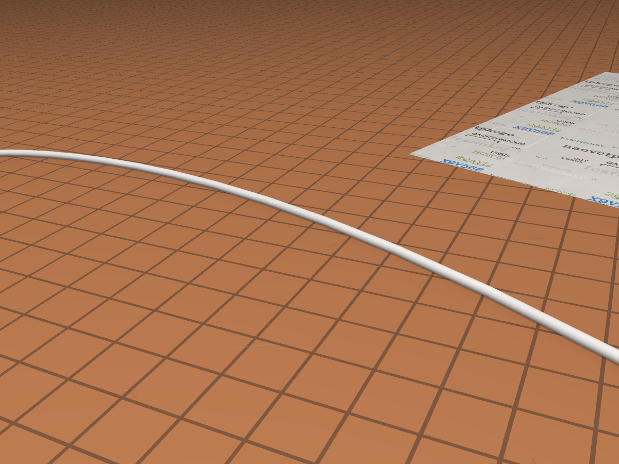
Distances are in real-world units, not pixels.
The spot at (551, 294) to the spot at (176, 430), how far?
5.8 in

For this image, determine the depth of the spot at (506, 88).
21 in

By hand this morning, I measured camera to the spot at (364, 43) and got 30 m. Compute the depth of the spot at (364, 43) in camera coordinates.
I think there's been a mix-up: it looks like 29.5 in, not 30 m.

